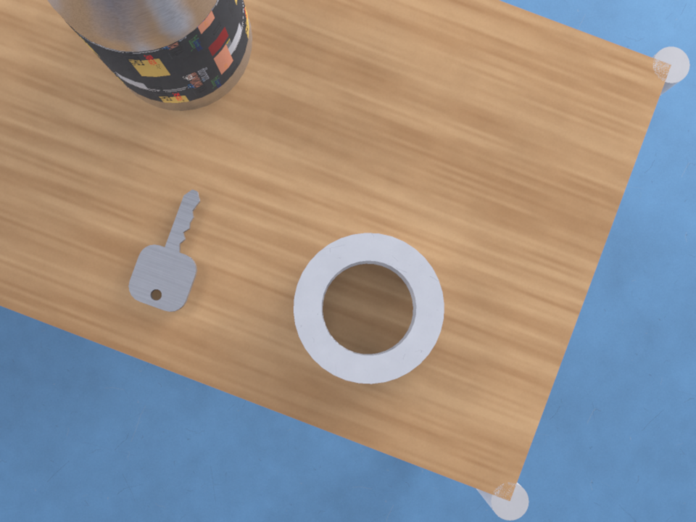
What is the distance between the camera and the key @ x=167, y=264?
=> approximately 40.1 cm
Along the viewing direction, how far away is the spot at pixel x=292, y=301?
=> approximately 40.4 cm
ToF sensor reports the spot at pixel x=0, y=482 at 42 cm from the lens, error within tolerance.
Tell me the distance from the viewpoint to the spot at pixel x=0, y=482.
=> 42 cm
